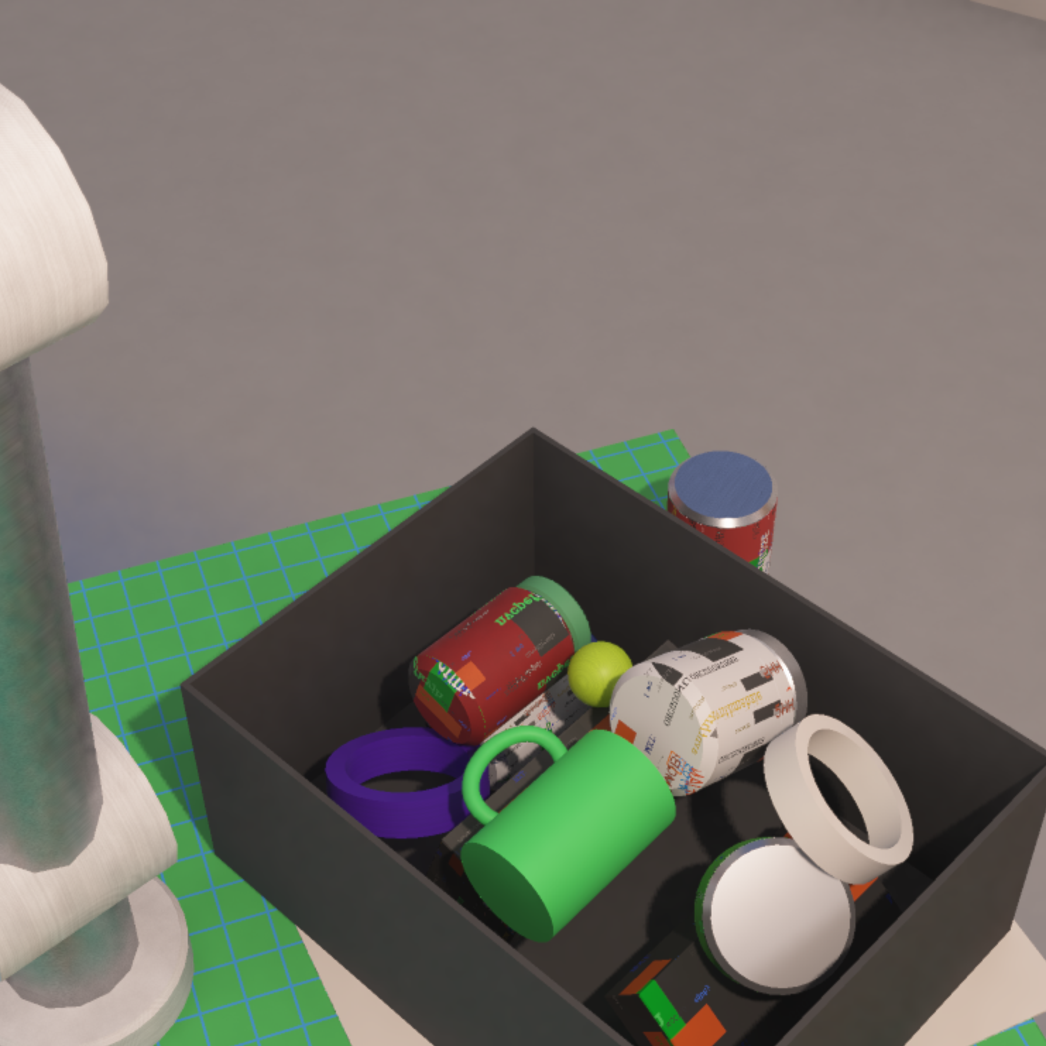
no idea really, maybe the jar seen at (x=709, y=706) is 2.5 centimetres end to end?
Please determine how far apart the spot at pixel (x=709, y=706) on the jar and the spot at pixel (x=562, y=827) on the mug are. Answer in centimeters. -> 10.6 centimetres
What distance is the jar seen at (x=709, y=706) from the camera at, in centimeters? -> 110.6 centimetres
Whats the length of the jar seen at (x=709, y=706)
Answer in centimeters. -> 11.1 centimetres
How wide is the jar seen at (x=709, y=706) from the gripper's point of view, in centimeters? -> 7.6 centimetres
